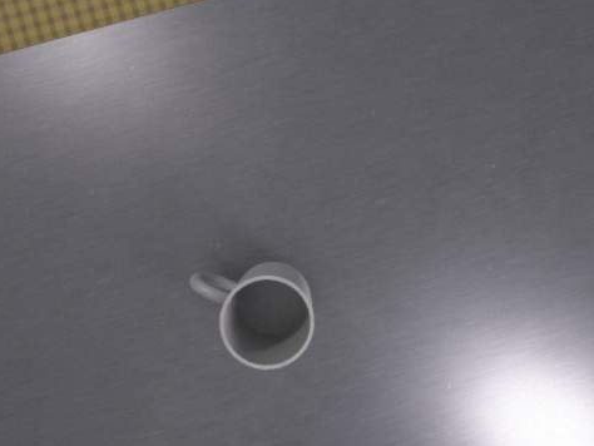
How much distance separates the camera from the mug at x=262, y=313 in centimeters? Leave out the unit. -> 44.9
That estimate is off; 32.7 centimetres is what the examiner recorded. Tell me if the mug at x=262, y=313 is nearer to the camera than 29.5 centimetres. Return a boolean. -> false
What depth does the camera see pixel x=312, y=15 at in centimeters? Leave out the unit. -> 32.2
